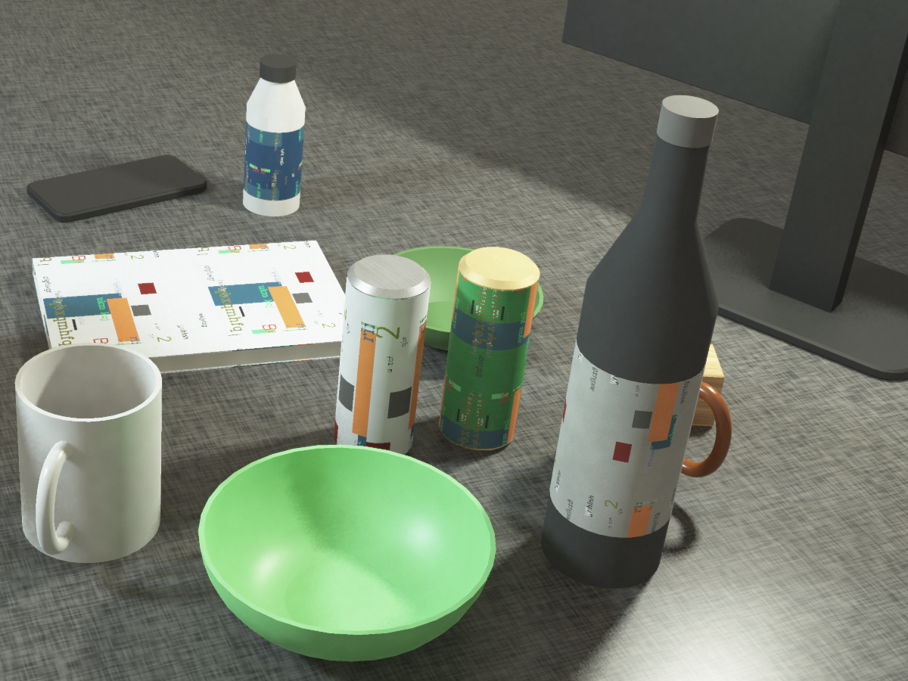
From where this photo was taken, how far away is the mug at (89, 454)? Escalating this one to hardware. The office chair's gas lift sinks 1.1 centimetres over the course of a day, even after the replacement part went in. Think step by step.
Physical size ≈ 8.0 cm
Endpoints: (18, 452), (160, 452)
Size in the image = 160 - 18 = 142 px
Focal length ≈ 1520 px
Distance = focal length × physical size / size in the image = 1520 × 8.0 / 142 = 85.6 cm
